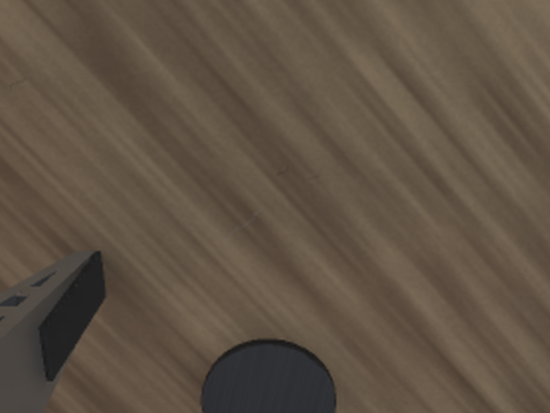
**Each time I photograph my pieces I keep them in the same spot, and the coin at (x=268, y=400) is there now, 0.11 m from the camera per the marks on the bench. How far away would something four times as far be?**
0.44 m.

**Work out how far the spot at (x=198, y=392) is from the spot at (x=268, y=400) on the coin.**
Approximately 0.011 m.

